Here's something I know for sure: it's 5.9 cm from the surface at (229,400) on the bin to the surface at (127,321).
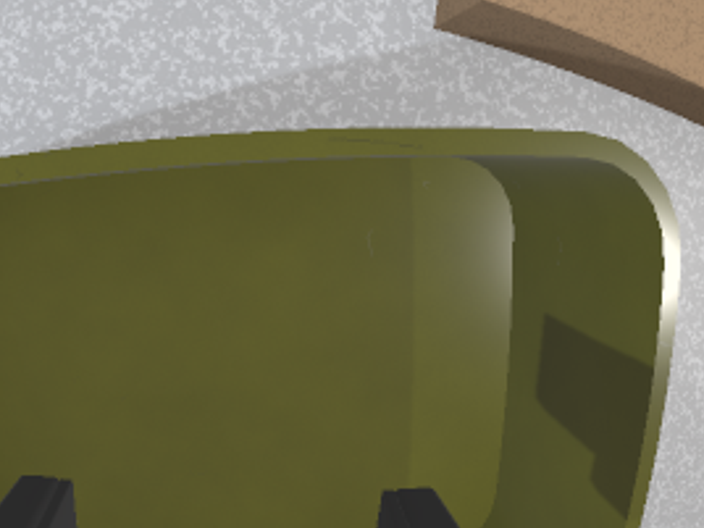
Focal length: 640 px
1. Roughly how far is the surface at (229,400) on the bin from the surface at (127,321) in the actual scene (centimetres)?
5.9 cm
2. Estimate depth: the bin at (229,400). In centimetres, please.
About 28.2 cm
